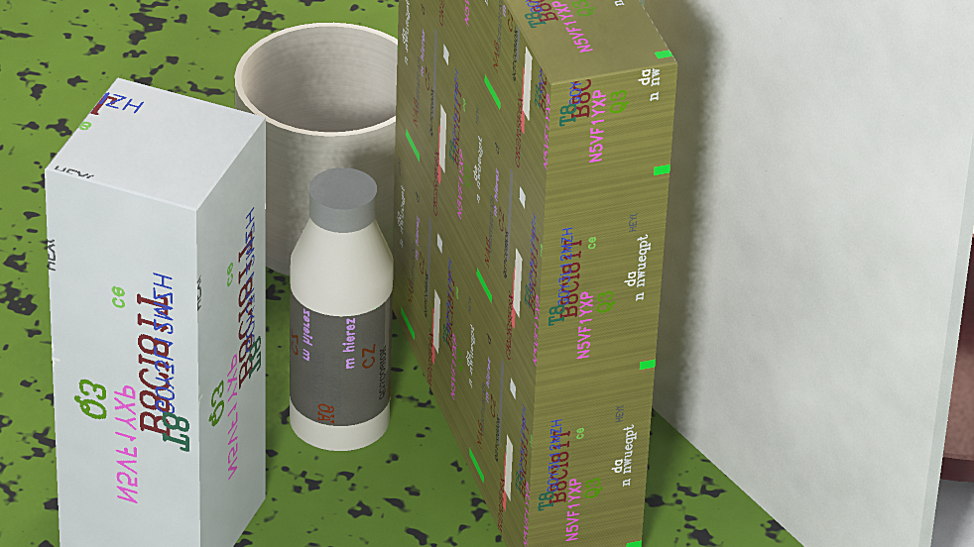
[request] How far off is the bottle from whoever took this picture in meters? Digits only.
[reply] 1.94
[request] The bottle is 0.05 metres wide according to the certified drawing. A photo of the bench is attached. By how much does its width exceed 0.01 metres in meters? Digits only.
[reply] 0.04
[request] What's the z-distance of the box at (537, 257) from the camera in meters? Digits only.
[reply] 1.98
